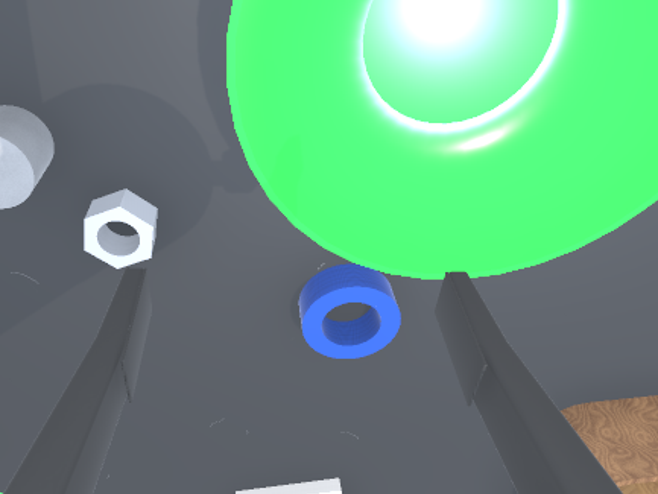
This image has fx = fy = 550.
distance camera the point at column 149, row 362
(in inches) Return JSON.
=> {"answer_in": 12.8}
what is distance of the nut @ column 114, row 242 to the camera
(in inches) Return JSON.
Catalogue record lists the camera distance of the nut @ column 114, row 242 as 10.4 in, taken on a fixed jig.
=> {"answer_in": 10.4}
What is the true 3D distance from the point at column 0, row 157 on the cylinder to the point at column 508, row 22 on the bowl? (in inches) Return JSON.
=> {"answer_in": 8.5}
